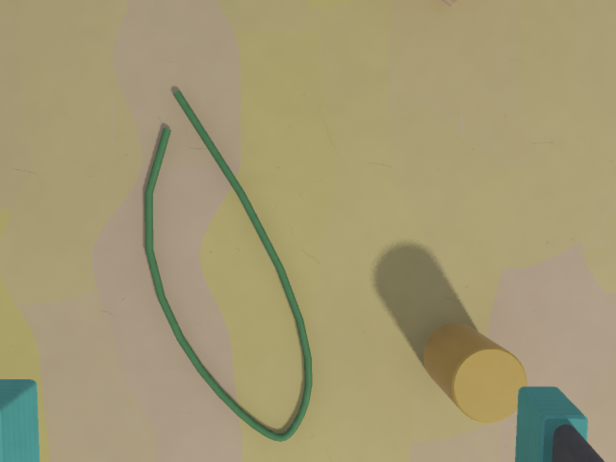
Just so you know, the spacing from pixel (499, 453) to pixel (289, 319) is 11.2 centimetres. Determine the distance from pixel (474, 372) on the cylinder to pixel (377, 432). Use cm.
6.7 centimetres.

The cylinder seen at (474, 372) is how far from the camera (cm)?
24.8 centimetres.

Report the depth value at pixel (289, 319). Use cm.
29 centimetres.

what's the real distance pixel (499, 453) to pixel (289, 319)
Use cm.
11.2 centimetres.

